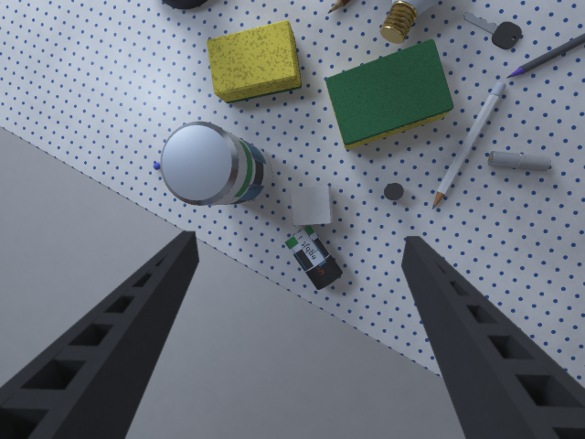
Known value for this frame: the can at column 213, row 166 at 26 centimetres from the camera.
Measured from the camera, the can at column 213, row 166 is 26 centimetres away.
